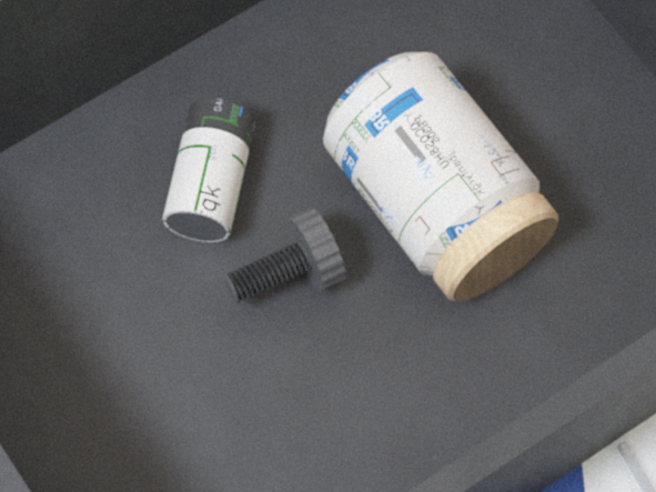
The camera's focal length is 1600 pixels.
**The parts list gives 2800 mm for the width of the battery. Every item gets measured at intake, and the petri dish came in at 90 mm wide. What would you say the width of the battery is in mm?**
It looks closer to 32 mm, so I'd double-check that 2800 mm.

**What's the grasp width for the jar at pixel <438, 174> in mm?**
67 mm

